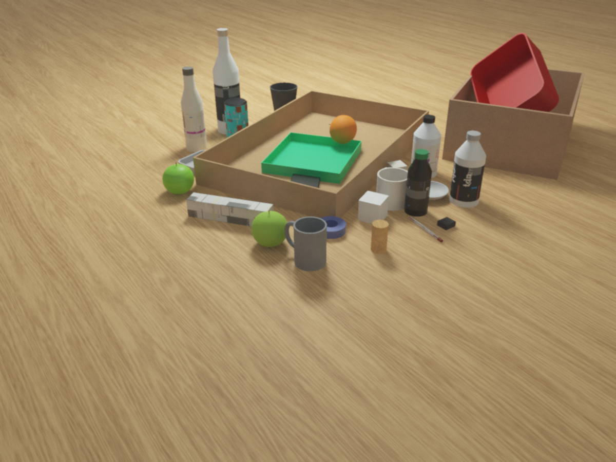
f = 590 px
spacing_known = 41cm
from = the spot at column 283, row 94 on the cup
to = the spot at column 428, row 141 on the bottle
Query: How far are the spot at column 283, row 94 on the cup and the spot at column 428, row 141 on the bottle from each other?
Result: 41cm
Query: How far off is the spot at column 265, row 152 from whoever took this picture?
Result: 120.2cm
